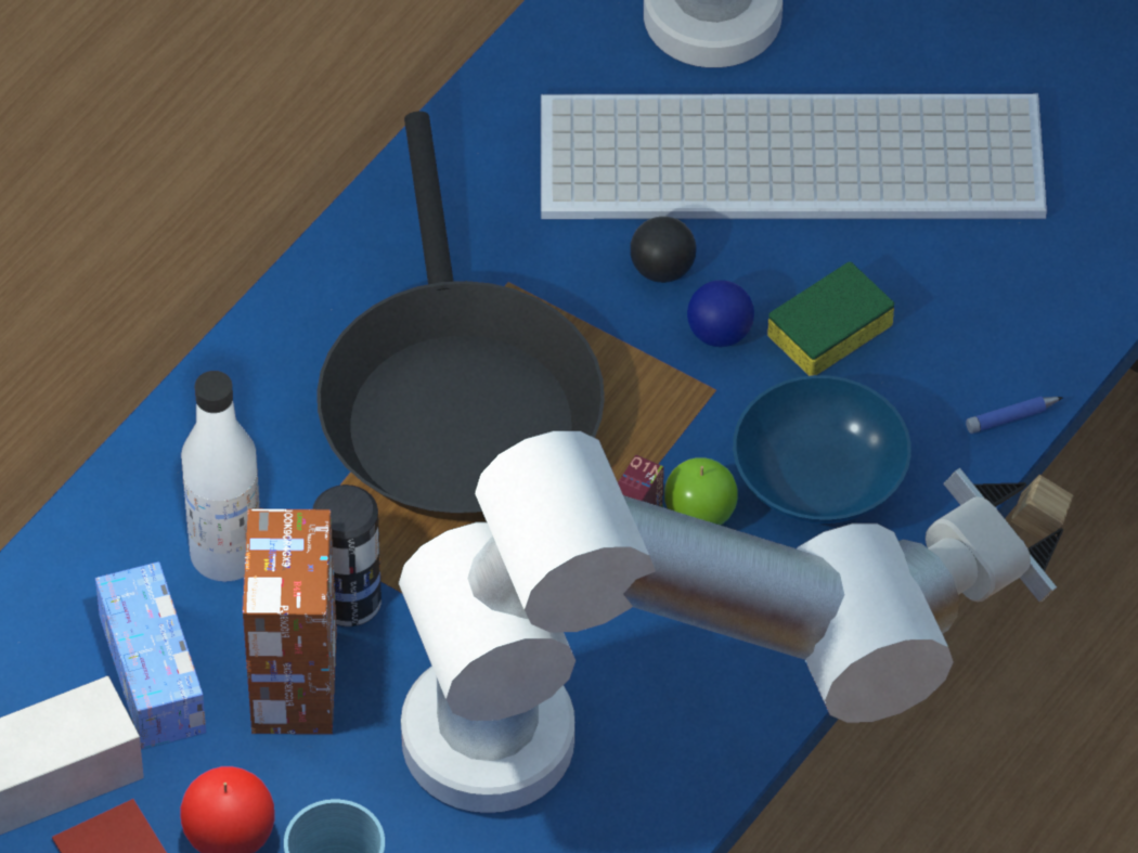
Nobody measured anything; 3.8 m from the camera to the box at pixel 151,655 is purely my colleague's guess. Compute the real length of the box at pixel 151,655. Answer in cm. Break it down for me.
Depth ≈ 445.8 cm
Endpoints: (124, 571), (177, 739)
Size in the image = √((177 - 124)² + (739 - 571)²) = 176 px
Focal length ≈ 5510 px
Real size = depth · size in the image / focal length = 445.8 · 176 / 5510 = 14.2 cm
